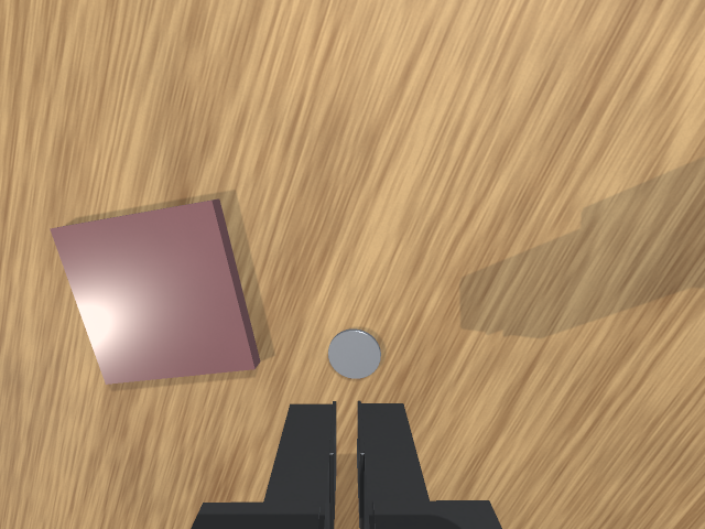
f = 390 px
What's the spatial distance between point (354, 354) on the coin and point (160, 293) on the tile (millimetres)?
79 mm
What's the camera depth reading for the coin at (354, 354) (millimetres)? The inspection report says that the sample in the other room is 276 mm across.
153 mm
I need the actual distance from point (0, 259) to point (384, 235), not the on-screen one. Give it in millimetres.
160 mm
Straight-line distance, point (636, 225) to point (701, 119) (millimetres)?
36 mm
